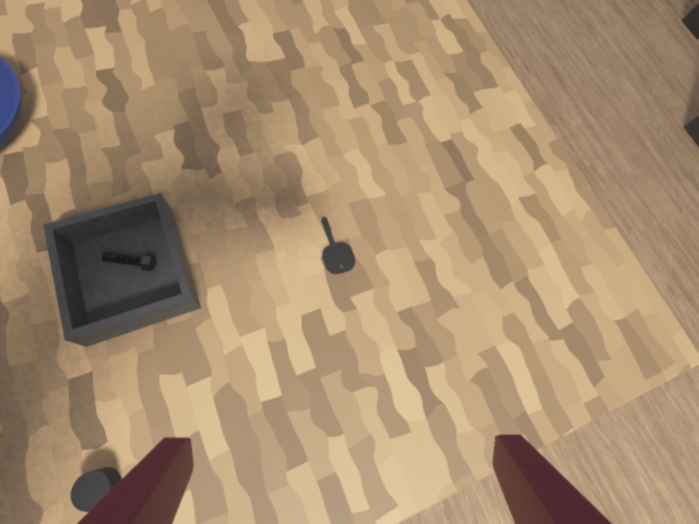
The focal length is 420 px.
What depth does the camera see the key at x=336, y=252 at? About 0.367 meters.
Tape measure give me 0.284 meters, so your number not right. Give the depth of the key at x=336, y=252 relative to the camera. 0.284 meters.
